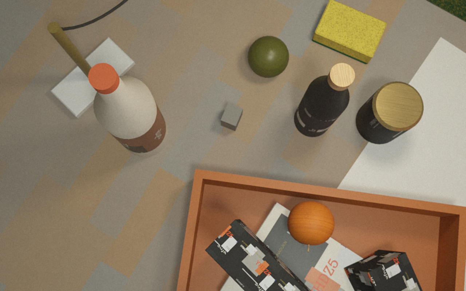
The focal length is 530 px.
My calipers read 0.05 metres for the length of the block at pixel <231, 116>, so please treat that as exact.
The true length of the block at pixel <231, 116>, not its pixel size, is 0.05 metres.
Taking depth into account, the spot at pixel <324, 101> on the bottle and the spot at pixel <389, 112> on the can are 0.15 metres apart.
